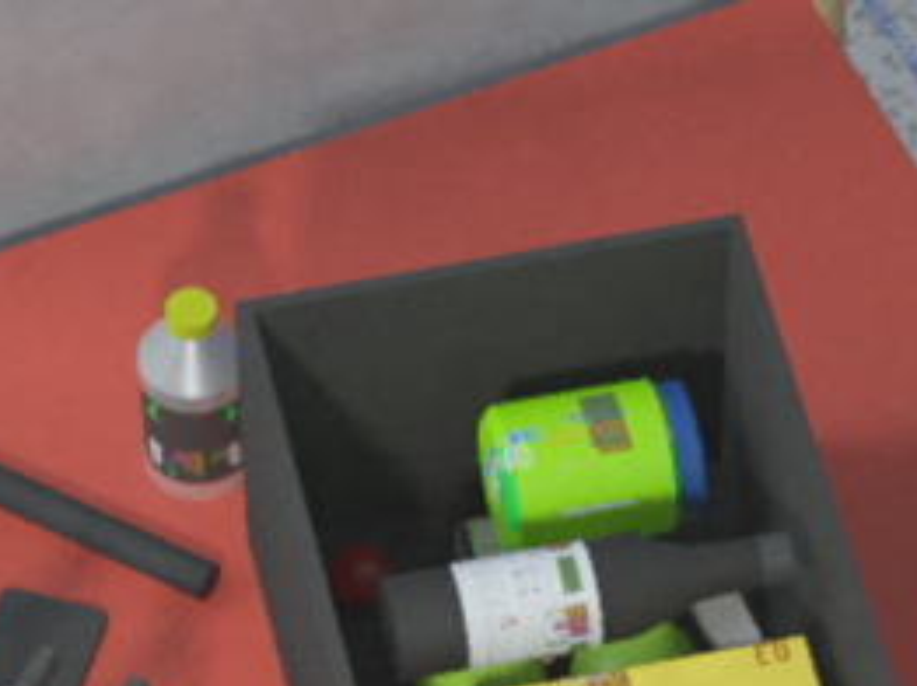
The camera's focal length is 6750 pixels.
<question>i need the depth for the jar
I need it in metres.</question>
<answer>3.88</answer>
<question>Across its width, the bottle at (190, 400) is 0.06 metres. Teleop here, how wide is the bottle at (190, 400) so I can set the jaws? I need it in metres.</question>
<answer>0.06</answer>
